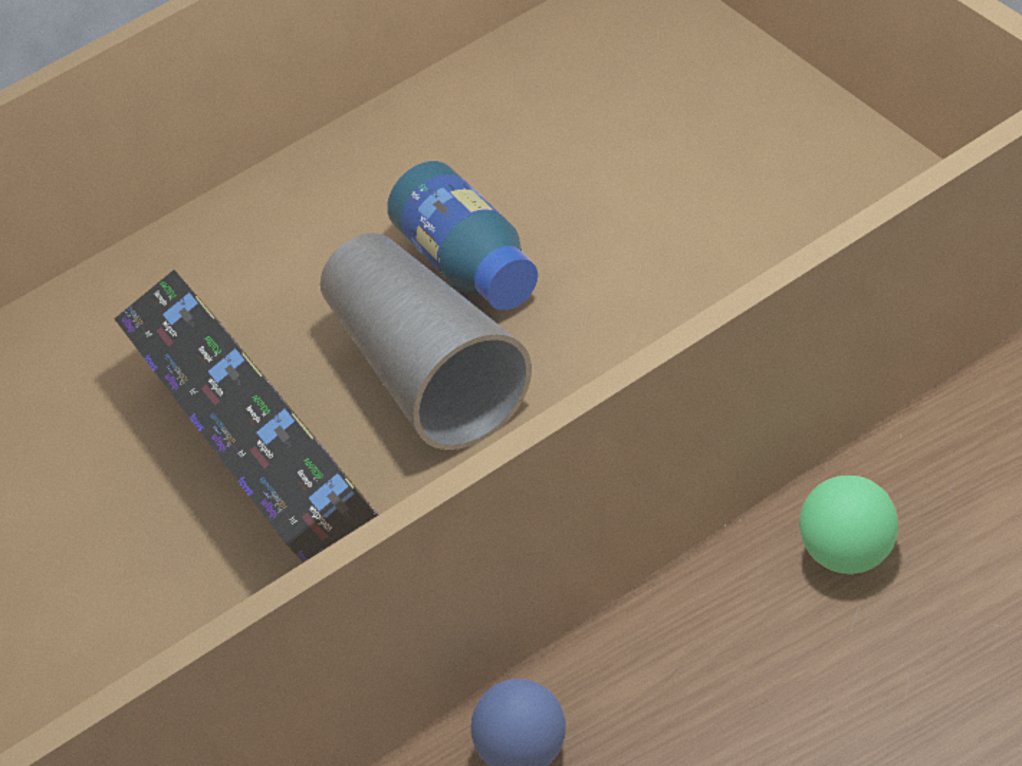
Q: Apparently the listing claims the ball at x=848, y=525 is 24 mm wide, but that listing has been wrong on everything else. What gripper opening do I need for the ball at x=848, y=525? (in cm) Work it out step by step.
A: Distance from the camera ≈ 90.6 cm
Endpoints: (799, 524), (897, 524)
Size in the image = 897 - 799 = 98 px
Focal length ≈ 2100 px
Real size = distance from the camera · size in the image / focal length = 90.6 · 98 / 2100 = 4.2 cm
